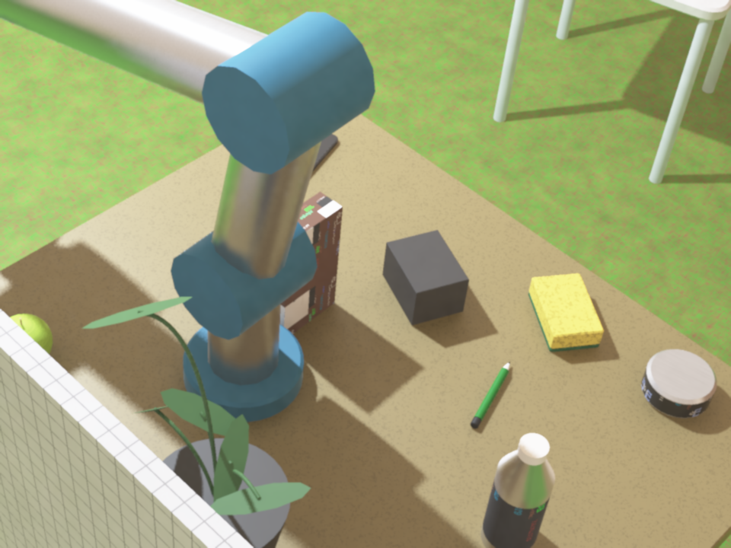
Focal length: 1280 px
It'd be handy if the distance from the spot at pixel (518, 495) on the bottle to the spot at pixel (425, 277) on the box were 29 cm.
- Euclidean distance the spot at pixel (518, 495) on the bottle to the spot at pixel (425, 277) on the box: 37 cm.
